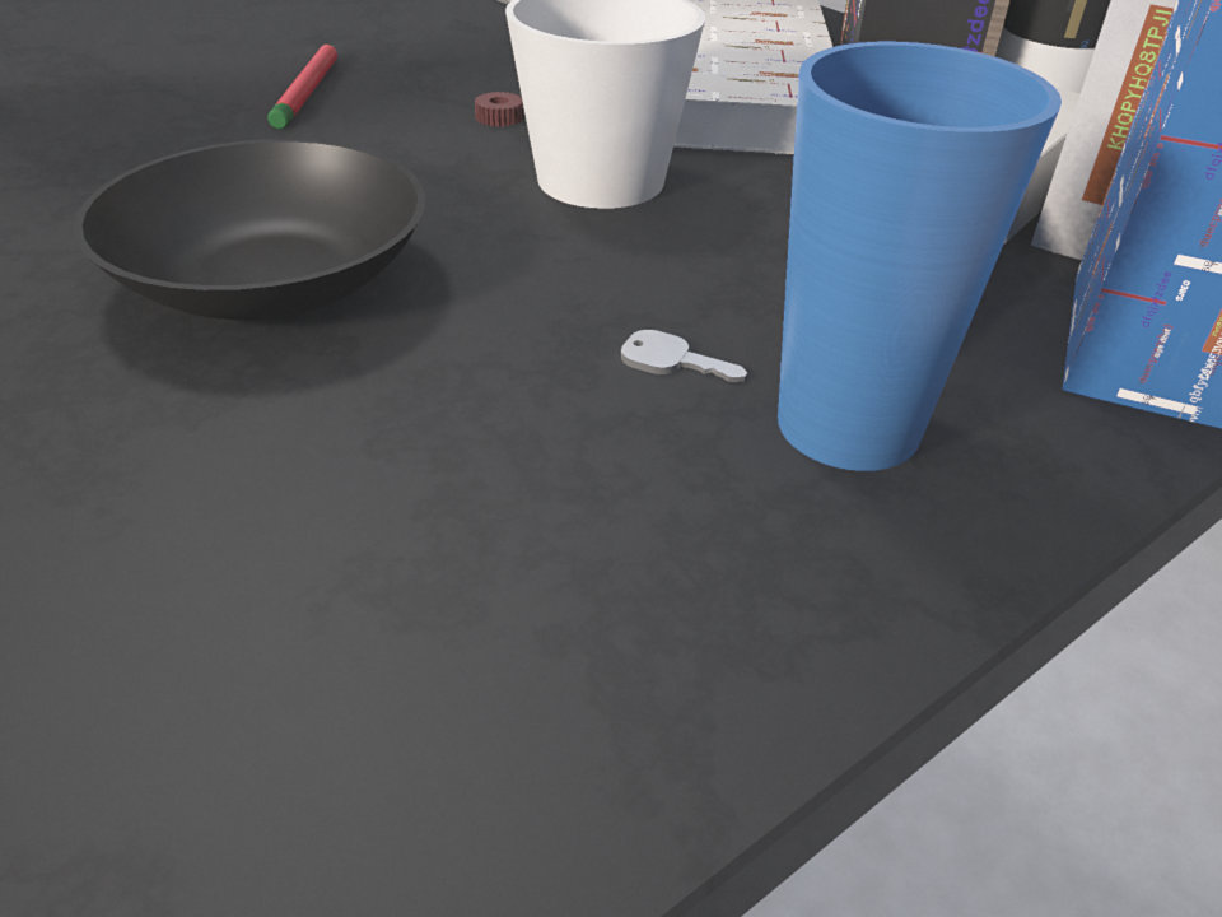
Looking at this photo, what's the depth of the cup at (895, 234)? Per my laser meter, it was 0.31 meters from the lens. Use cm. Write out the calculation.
Distance from the camera = 31.0 cm, as given
No estimate is needed, so the answer is 31.0 cm.
